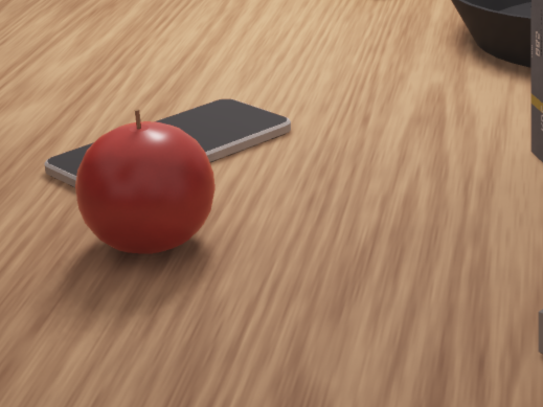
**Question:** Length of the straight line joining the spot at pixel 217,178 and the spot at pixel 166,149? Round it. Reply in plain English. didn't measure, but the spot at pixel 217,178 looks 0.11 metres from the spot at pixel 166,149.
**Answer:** The spot at pixel 217,178 and the spot at pixel 166,149 are 0.12 metres apart.

